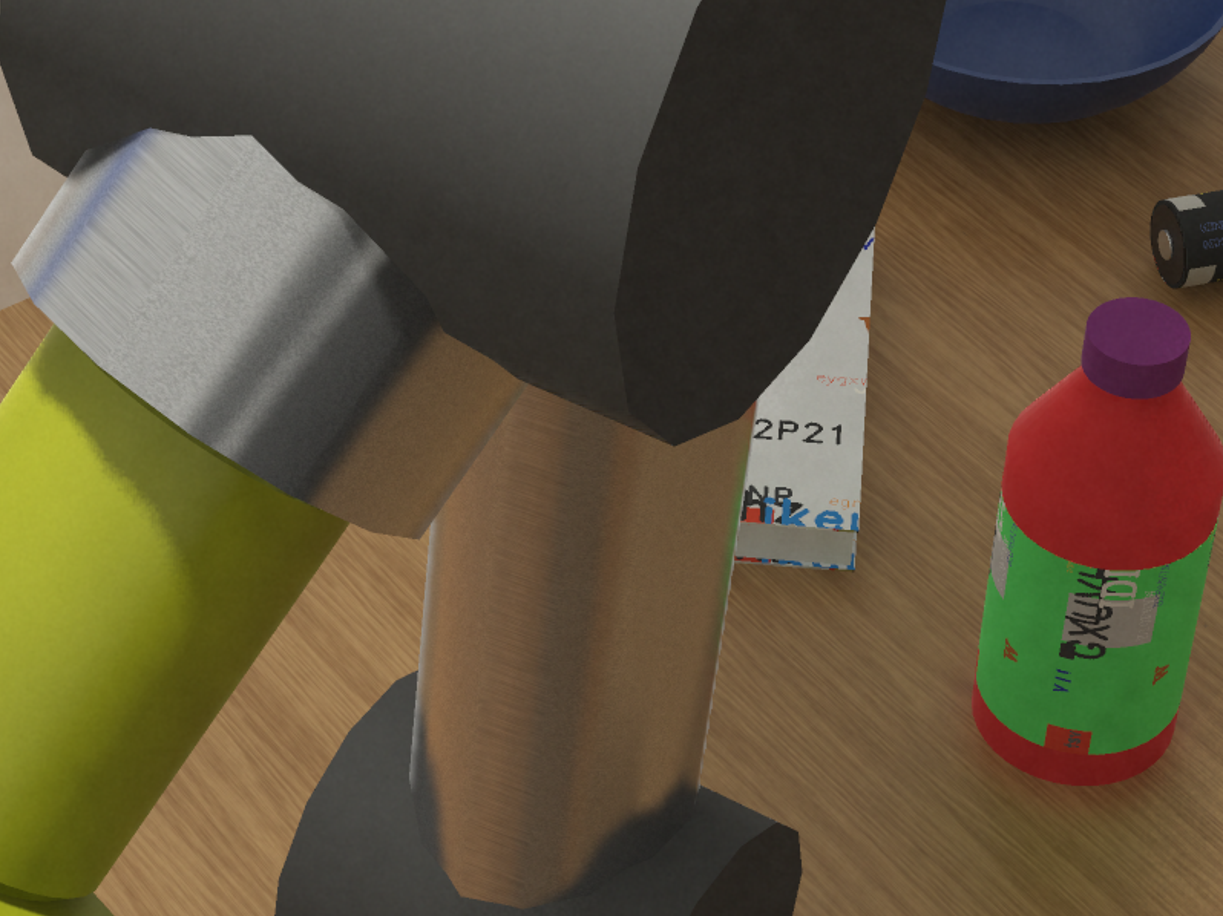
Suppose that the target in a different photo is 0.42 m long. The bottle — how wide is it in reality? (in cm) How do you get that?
Depth ≈ 98.4 cm
Opposite edges: (997, 520), (1207, 561)
Apparent size = √((1207 − 997)² + (561 − 520)²) = 214 px
Focal length ≈ 3270 px
True size = depth × apparent size ÷ focal length = 98.4 × 214 ÷ 3270 = 6.4 cm
